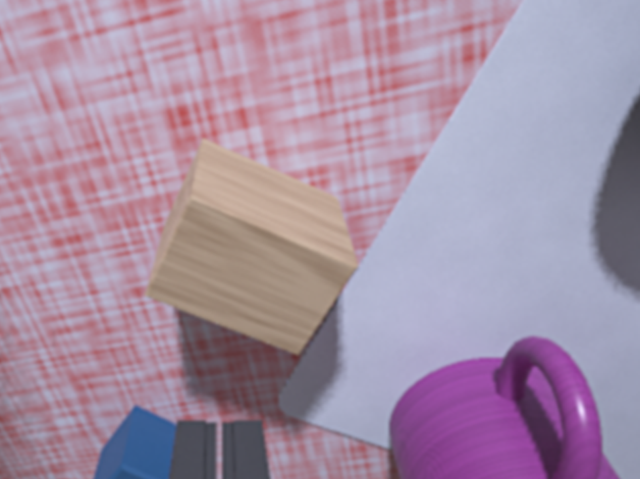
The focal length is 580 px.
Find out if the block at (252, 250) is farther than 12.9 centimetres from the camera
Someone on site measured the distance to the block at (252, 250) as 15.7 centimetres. Yes.
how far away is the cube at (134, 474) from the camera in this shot 21.3 centimetres.
